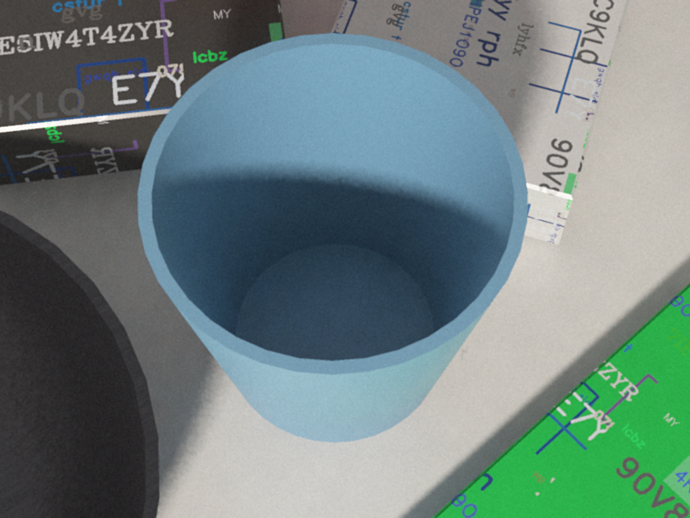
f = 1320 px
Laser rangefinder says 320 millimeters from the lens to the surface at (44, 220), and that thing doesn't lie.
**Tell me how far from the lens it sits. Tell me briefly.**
320 millimeters from the camera.

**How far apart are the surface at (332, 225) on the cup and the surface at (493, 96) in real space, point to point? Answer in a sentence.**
I get 48 millimeters.

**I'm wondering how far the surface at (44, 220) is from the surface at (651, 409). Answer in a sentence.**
I get 150 millimeters.

